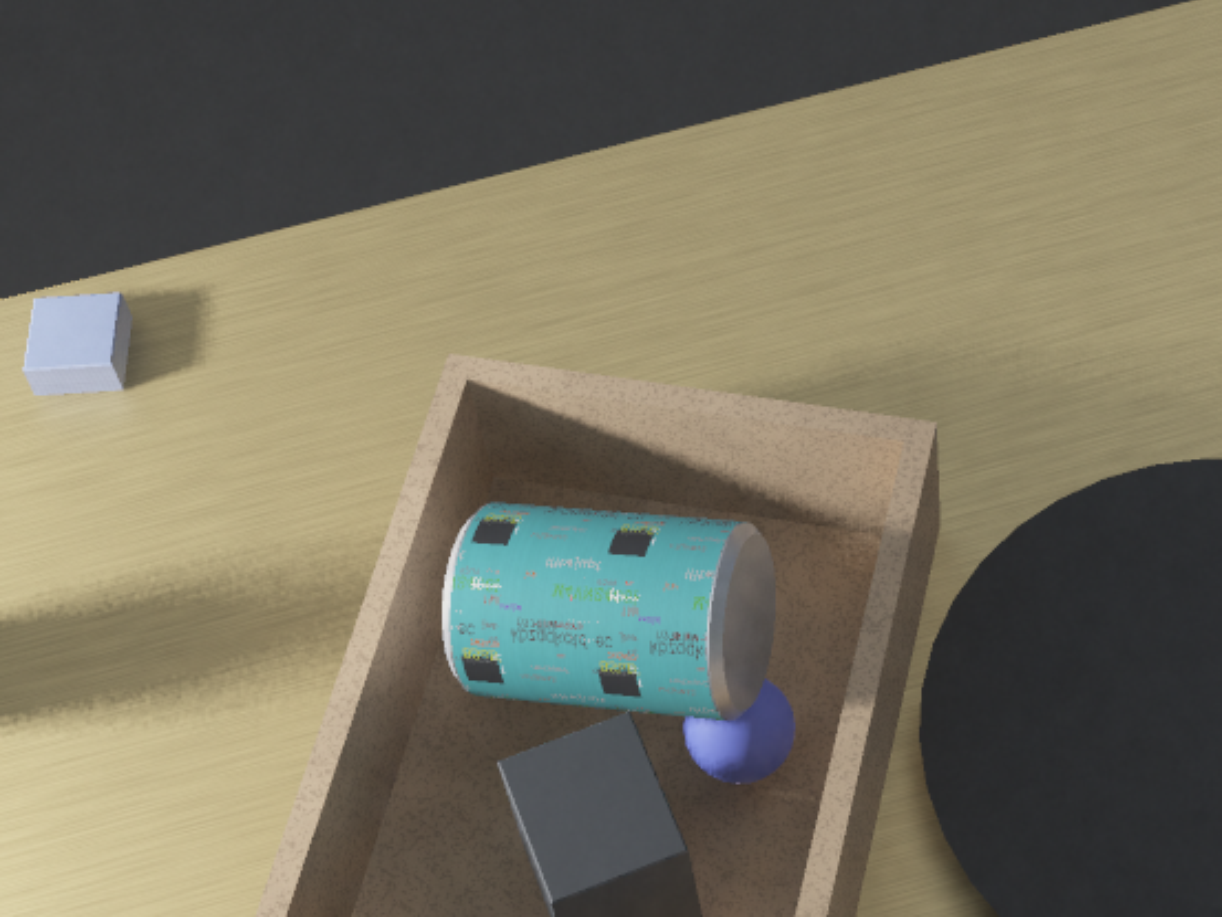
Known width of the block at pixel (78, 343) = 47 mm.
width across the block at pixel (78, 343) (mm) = 47
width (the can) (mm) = 78
